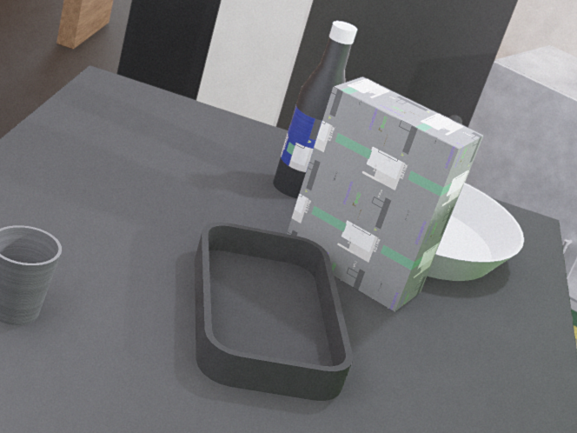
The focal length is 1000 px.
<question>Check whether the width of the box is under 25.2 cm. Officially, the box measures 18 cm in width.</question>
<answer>Yes</answer>
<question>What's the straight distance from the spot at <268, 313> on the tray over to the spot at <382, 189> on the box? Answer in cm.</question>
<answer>19.9</answer>
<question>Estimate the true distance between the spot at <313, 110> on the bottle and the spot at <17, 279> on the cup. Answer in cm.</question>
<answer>52.5</answer>
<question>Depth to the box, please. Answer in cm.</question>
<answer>116.6</answer>
